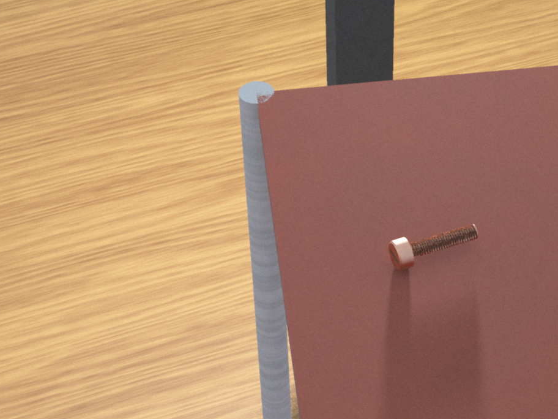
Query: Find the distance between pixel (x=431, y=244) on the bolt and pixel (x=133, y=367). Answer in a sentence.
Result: Between pixel (x=431, y=244) on the bolt and pixel (x=133, y=367), the distance is 184.2 cm.
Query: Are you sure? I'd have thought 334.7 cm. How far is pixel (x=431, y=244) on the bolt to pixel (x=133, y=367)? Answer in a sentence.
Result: The distance from pixel (x=431, y=244) on the bolt to pixel (x=133, y=367) is 184.2 cm.
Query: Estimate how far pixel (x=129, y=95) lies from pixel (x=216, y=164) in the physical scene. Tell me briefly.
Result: Straight-line distance, pixel (x=216, y=164) to pixel (x=129, y=95): 26.7 cm.
